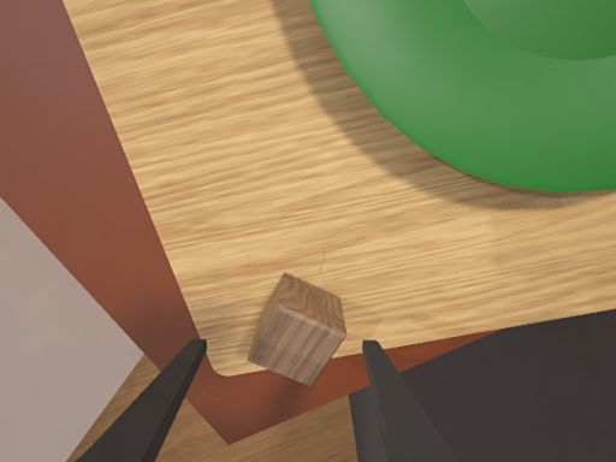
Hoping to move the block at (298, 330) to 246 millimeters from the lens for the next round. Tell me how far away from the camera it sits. ~127 millimeters.
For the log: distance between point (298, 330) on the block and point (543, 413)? ~483 millimeters.
